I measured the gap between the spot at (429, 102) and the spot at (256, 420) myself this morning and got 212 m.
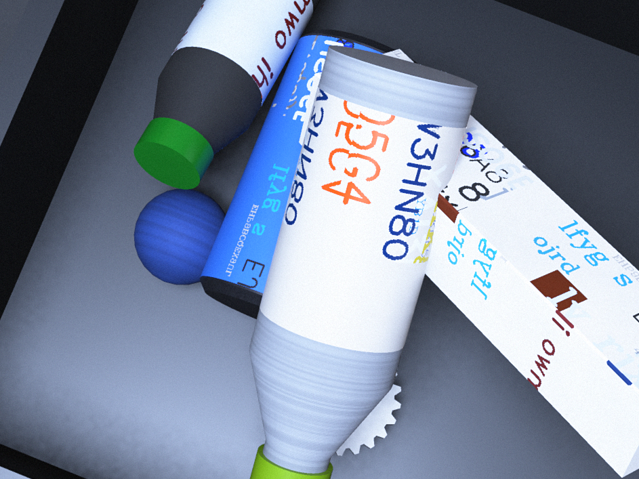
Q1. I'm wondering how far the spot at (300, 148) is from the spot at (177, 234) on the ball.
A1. 69 millimetres

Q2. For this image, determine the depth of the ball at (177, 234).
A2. 656 millimetres

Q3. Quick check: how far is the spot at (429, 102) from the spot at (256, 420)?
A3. Roughly 212 millimetres. The 212 m figure must have the wrong number or unit.

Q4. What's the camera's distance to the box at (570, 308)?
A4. 517 millimetres

